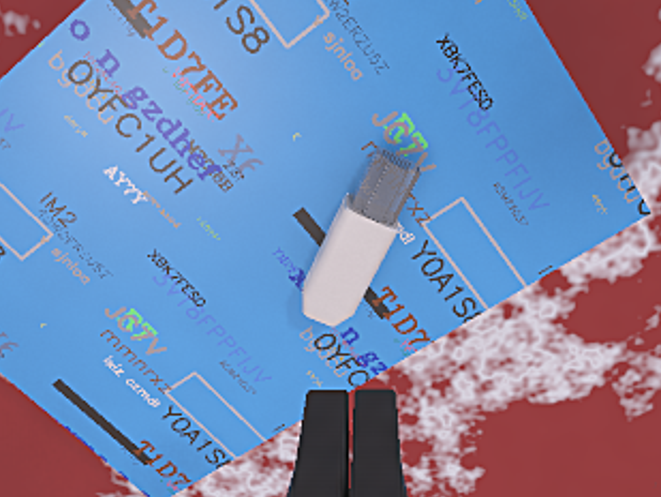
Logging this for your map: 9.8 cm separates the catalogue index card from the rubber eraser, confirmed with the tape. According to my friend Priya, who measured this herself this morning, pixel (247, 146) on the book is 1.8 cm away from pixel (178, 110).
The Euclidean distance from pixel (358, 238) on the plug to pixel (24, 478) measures 18.5 cm.
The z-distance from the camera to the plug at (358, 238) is 17.4 cm.
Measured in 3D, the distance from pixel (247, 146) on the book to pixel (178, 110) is 1.8 cm.
